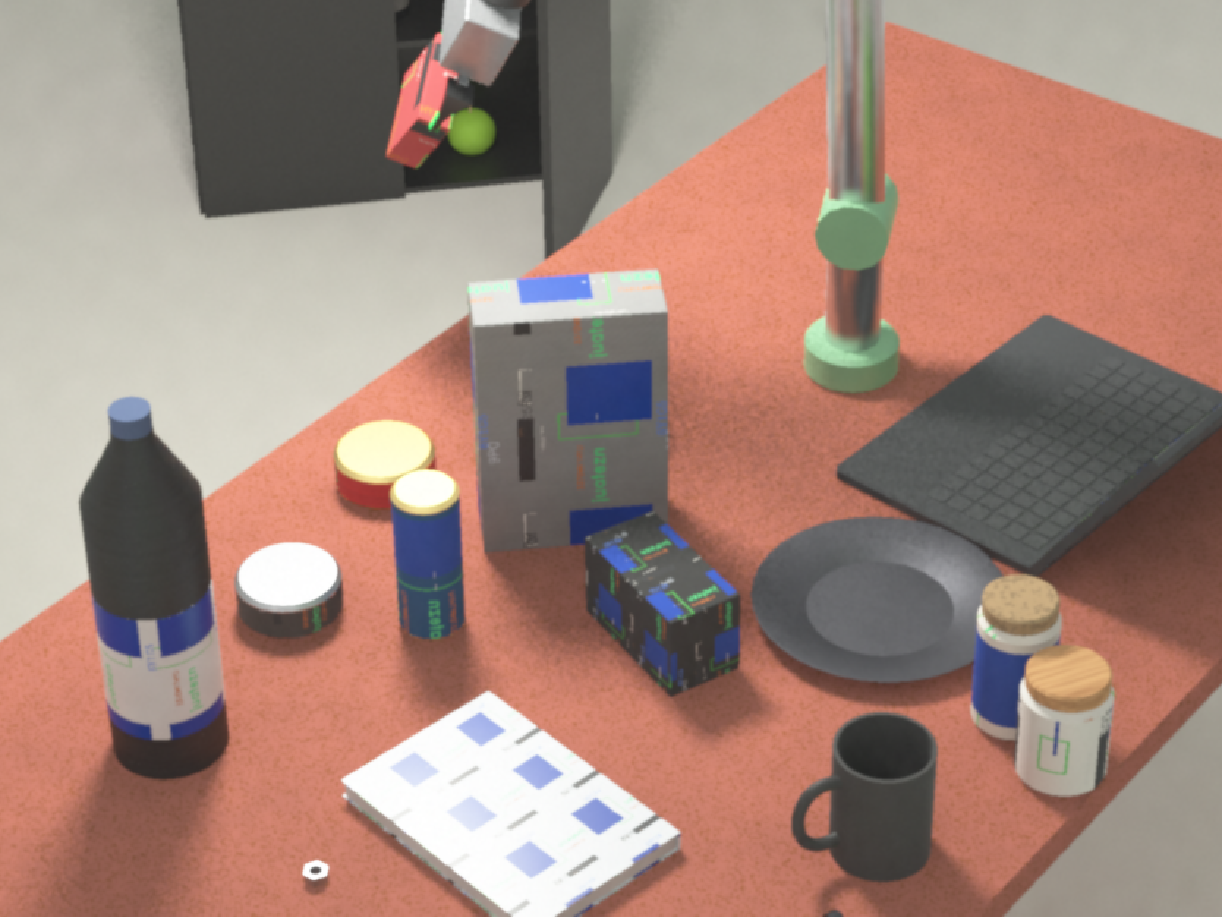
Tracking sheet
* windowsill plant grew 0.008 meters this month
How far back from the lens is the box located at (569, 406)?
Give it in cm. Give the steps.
Real size ≈ 15.4 cm
Edge pixels: (473, 415), (666, 406)
Size in the image = sqrt((666 - 473)^2 + (415 - 406)^2) = 193 px
Focal length ≈ 3110 px
Depth = focal length * real size / size in the image = 3110 * 15.4 / 193 = 248.2 cm
